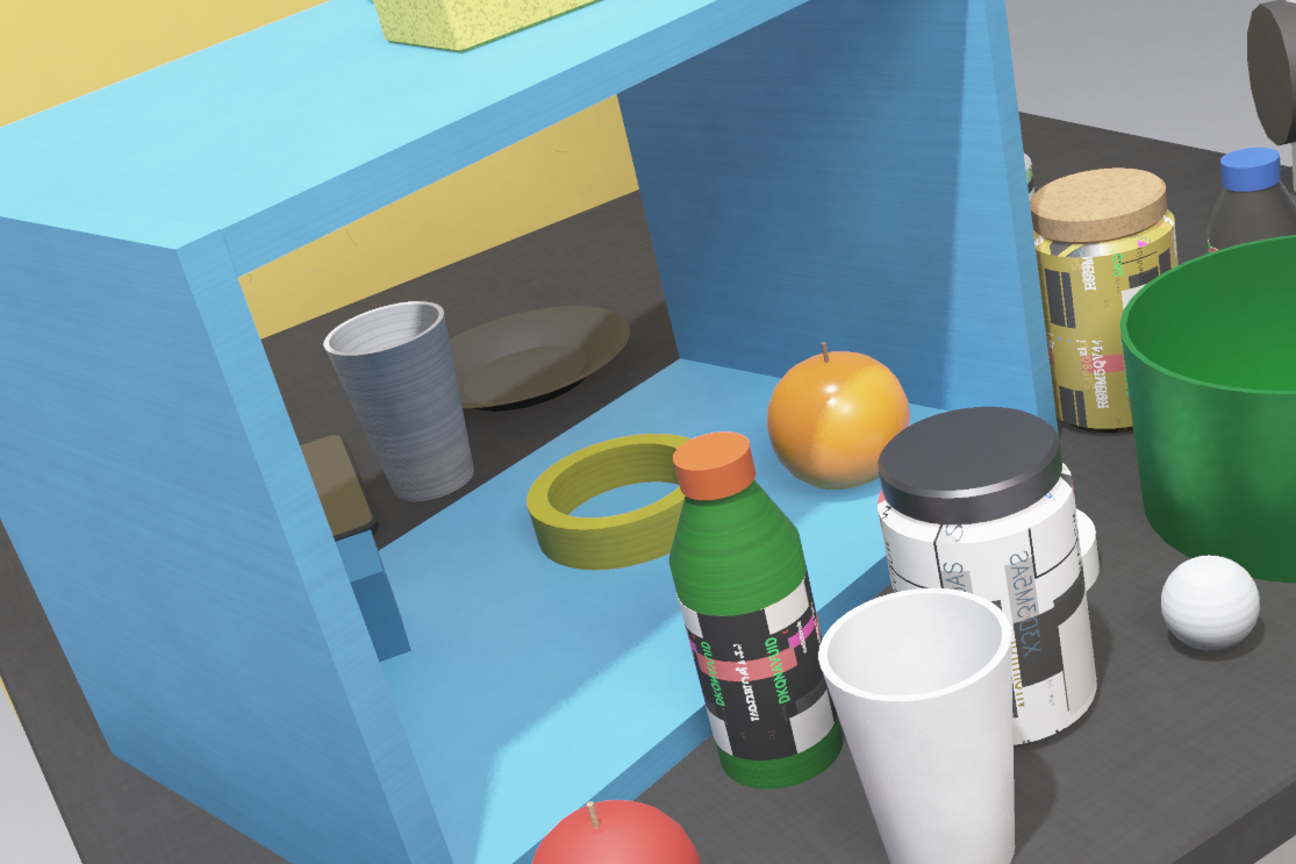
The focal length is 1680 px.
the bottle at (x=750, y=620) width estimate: 5.2 cm
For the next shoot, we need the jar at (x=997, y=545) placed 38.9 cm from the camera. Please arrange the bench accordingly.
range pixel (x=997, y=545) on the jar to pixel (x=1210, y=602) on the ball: 11.5 cm
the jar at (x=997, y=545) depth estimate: 62.8 cm
